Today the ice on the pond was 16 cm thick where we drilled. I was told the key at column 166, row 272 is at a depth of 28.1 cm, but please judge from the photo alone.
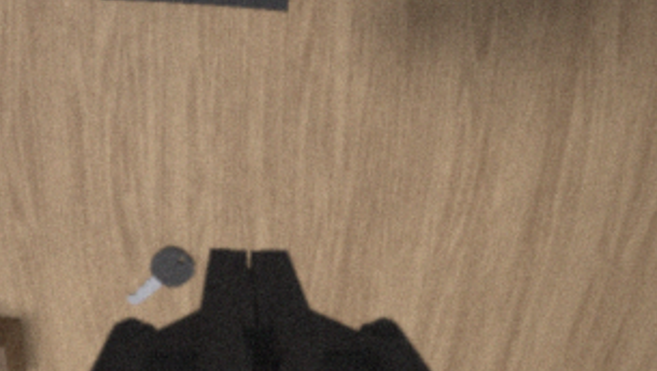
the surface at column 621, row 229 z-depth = 36.6 cm
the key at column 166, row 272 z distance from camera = 33.6 cm
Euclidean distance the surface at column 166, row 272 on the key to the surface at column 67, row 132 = 9.5 cm
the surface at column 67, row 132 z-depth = 30.2 cm
